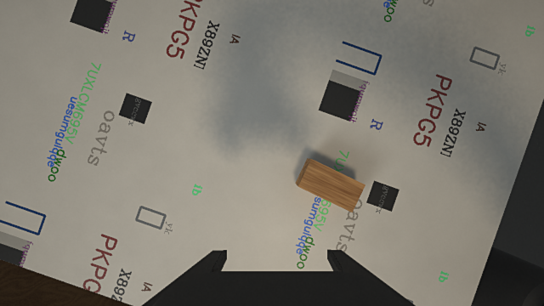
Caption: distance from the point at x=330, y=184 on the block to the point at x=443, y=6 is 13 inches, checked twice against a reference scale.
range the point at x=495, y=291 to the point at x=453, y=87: 13.1 inches
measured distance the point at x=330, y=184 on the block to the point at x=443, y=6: 13 inches
